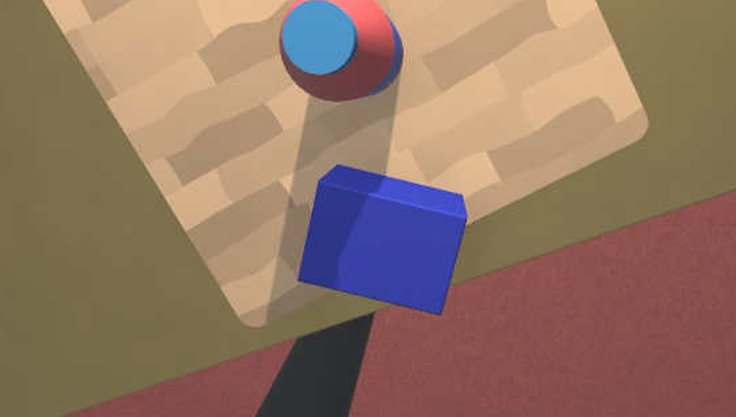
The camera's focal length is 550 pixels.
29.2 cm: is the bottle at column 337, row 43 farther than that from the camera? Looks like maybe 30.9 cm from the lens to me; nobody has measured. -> No.
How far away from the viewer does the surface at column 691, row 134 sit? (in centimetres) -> 34.3 cm.
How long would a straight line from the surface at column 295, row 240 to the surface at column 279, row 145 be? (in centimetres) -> 6.7 cm.
